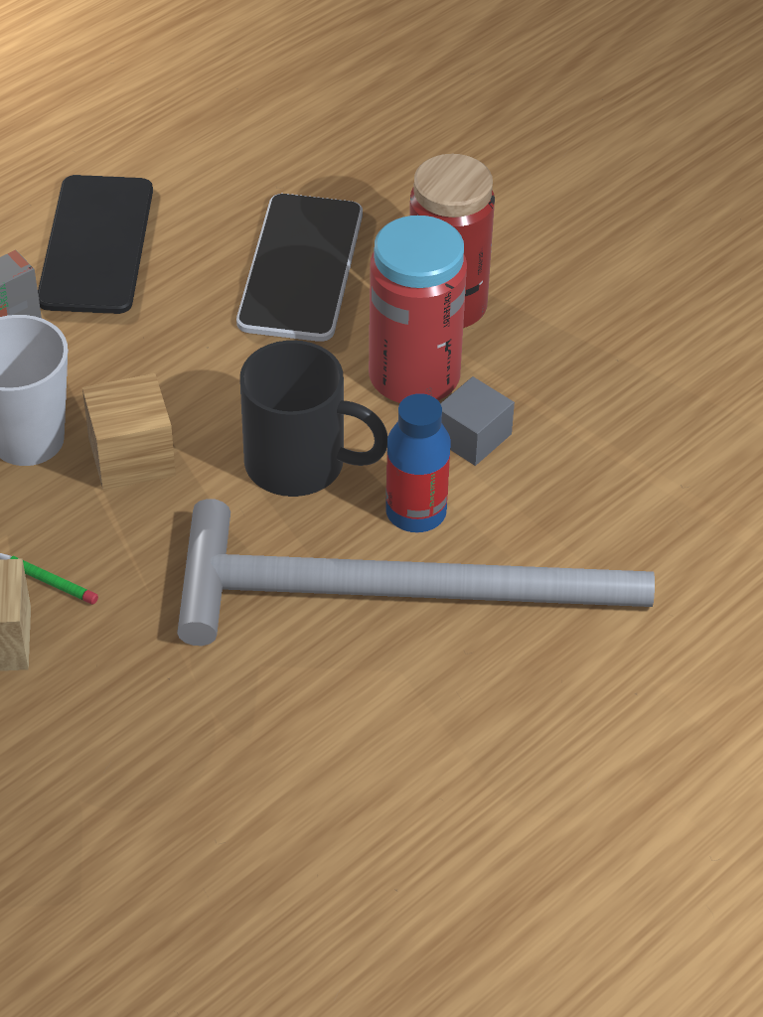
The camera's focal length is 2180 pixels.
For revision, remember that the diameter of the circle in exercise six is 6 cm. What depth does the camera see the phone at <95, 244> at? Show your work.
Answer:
True size ≈ 7.7 cm
Opposite edges: (49, 235), (141, 252)
Apparent size = √((141 - 49)² + (252 - 235)²) = 94 px
Distance = focal length × true size / apparent size = 2180 × 7.7 / 94 = 178.6 cm
